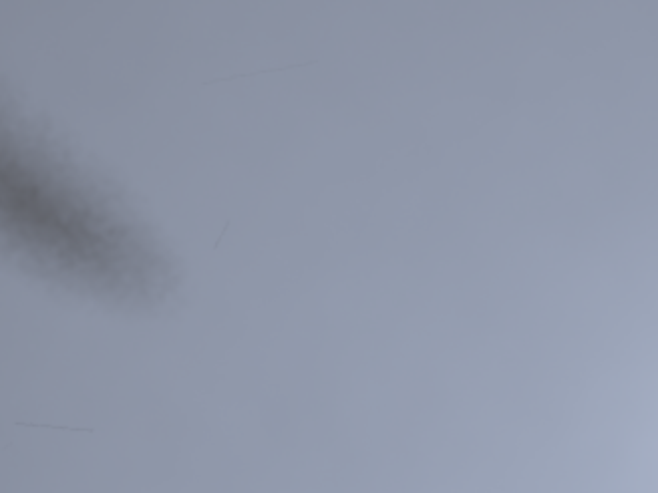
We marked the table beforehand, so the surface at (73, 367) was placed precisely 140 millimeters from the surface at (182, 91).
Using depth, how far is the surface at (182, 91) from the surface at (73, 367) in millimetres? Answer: 140 millimeters
